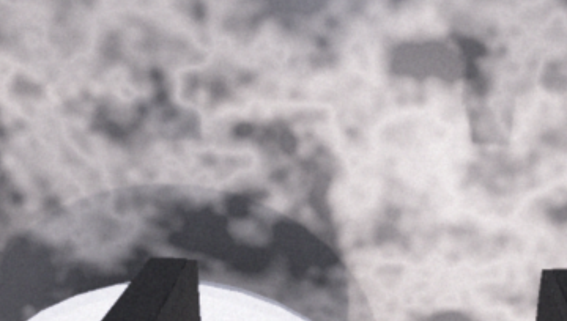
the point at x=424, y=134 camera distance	6.5 inches
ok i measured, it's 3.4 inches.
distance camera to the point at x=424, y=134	3.4 inches
